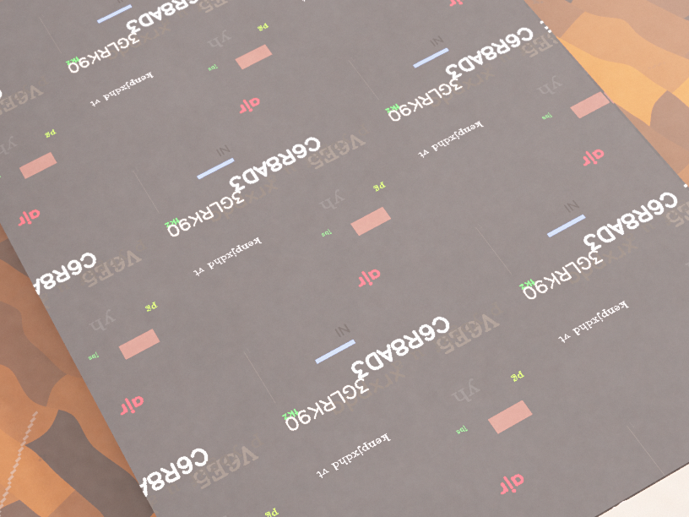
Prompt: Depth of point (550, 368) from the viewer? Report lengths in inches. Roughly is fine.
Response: In camera coordinates, point (550, 368) has a depth of 12 in.

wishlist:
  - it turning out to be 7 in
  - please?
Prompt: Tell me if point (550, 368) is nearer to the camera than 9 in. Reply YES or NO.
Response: NO.

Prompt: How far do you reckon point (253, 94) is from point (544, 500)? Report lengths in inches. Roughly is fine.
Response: Taking depth into account, point (253, 94) and point (544, 500) are 4 in apart.

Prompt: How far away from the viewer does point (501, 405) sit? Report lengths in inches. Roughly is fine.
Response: Point (501, 405) is at a depth of 12 in.

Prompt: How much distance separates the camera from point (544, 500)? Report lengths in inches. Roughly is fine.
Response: Point (544, 500) is at a depth of 11 in.

